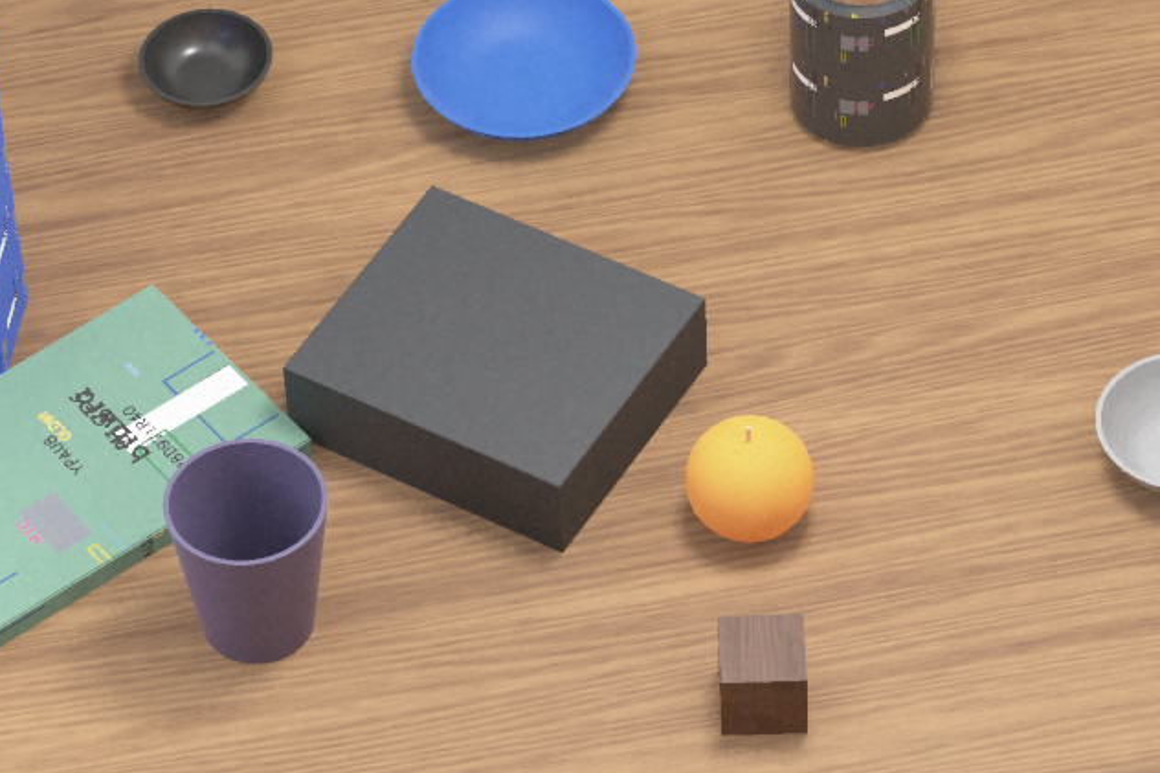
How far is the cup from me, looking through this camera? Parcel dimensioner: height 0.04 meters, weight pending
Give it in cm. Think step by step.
True size: about 11.8 cm
Endpoints: (245, 439), (245, 661)
Size in the image = 661 - 439 = 222 px
Focal length: about 5990 px
Distance = focal length * true size / size in the image = 5990 * 11.8 / 222 = 318.4 cm
